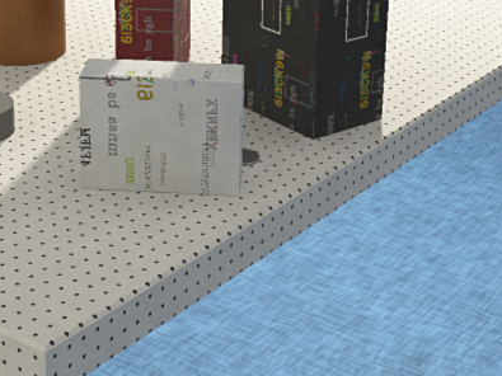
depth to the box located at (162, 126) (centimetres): 77.4
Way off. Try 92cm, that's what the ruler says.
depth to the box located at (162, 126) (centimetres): 92
